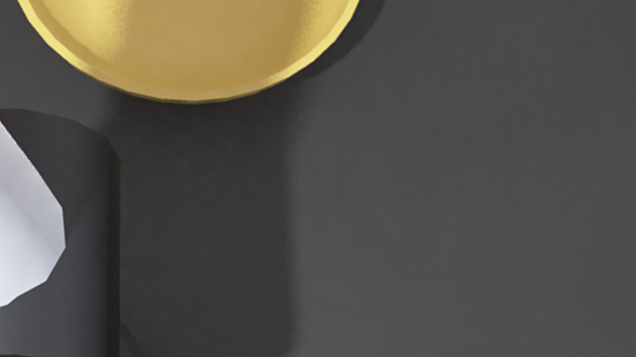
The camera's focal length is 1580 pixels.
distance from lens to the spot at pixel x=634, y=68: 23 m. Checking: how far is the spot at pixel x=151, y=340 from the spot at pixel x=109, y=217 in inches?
approximately 5.7 in
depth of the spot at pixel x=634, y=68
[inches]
It looks closer to 23 in, so I'd double-check that 23 m.
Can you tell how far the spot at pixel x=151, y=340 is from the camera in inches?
approximately 20.5 in
